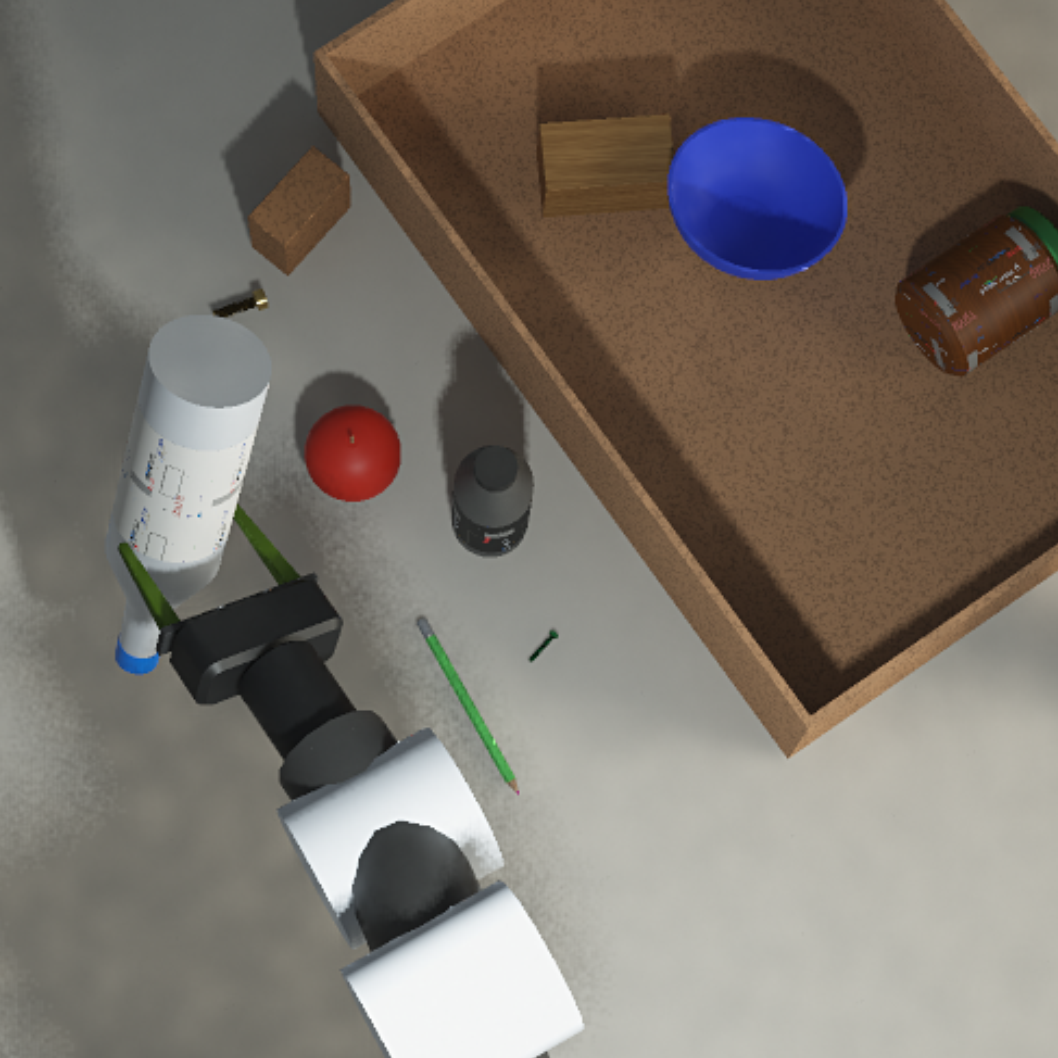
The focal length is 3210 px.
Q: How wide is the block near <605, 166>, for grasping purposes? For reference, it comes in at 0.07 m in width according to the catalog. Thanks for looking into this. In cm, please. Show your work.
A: Real size ≈ 7.0 cm (your figure)
No estimate is needed, so the answer is 7.0 cm.
